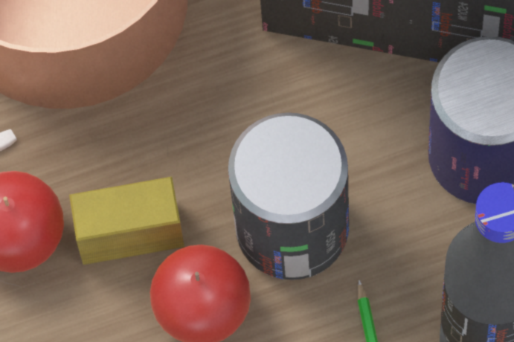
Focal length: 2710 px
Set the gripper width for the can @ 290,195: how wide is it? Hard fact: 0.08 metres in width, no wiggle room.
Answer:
0.08 metres
